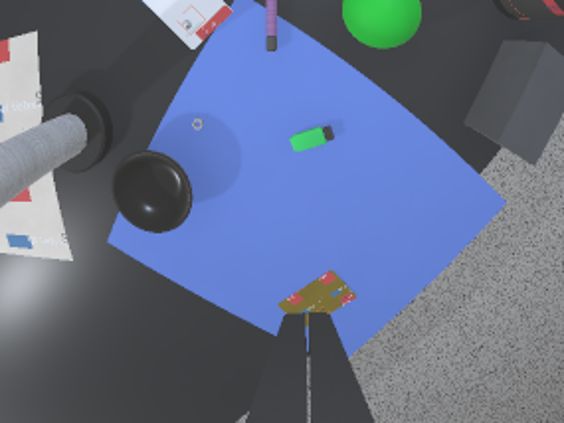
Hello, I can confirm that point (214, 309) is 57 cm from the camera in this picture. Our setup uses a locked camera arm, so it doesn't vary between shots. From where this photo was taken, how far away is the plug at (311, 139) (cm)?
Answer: That's 43.3 cm.
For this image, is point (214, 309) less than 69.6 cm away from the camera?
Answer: yes
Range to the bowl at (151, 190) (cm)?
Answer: The depth is 47.9 cm.
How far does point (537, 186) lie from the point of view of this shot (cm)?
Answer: The depth is 159.8 cm.
